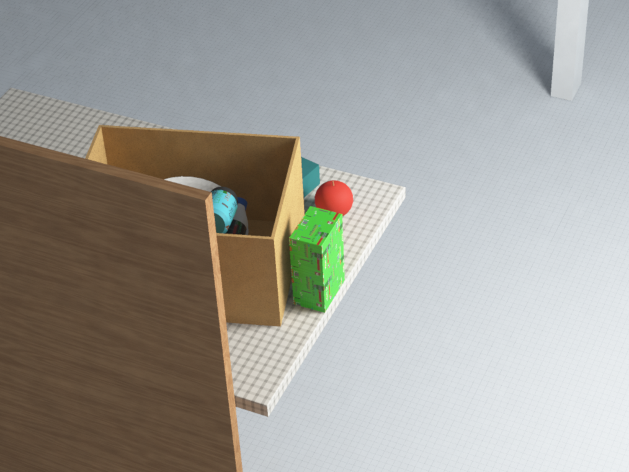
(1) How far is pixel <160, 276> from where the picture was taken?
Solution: I'd estimate 2.36 m.
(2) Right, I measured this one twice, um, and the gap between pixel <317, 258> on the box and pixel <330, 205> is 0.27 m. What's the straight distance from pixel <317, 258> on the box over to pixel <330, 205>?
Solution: It comes to 0.27 m.
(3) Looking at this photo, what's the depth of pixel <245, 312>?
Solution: The camera is 2.87 m from pixel <245, 312>.
